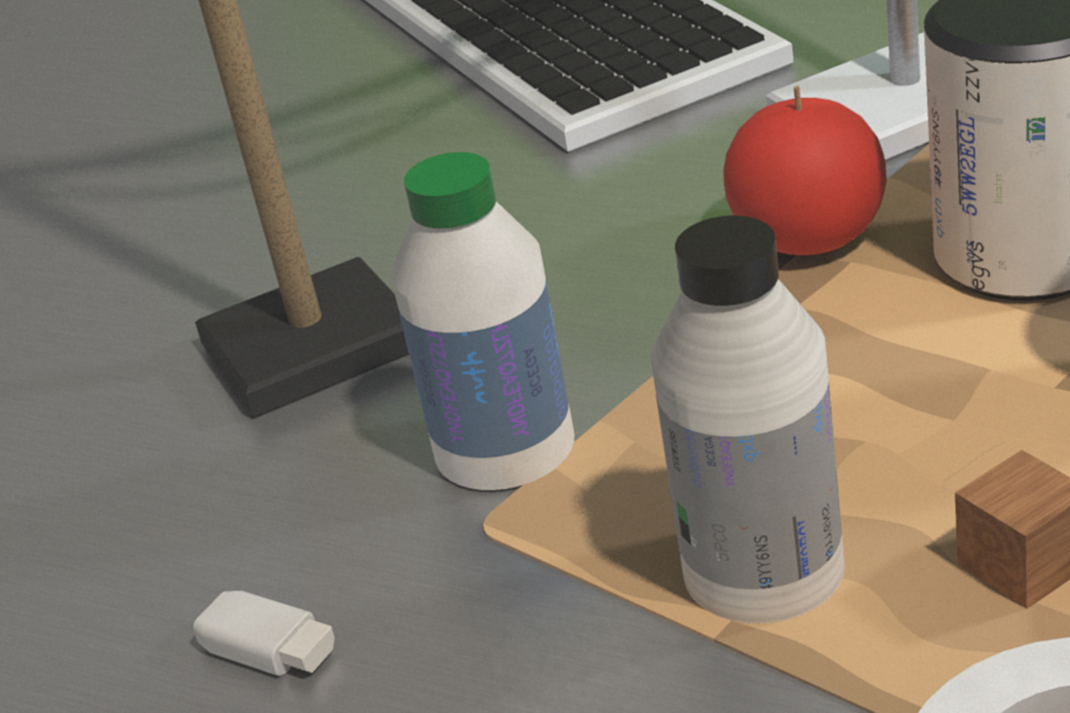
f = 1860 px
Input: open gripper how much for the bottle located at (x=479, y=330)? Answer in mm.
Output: Probably around 52 mm.
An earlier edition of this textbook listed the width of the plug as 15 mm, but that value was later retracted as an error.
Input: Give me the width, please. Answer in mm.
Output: It's about 24 mm across.
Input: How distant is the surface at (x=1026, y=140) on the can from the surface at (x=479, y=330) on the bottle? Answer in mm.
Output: roughly 216 mm
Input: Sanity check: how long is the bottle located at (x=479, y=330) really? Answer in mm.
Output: close to 125 mm
